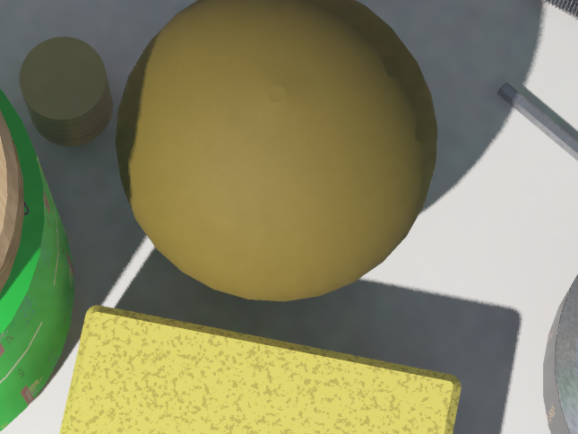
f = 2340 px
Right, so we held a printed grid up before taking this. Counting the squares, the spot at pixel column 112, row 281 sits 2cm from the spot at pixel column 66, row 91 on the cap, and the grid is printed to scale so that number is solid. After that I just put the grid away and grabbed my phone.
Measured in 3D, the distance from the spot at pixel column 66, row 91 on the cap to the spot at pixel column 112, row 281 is 2cm.
